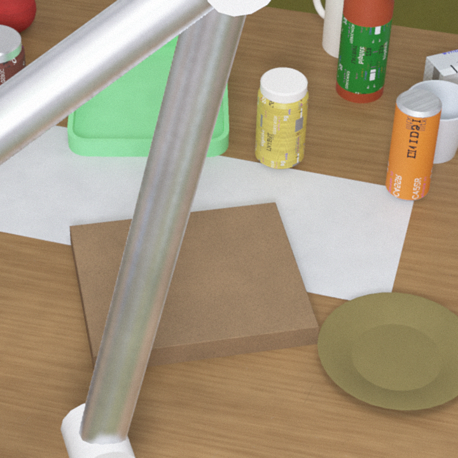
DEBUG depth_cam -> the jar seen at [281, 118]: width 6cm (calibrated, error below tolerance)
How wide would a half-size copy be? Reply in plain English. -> It works out to 3cm.
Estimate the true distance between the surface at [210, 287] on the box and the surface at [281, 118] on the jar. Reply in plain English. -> Straight line: 26cm.
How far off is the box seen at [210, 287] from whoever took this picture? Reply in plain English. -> The depth is 158cm.
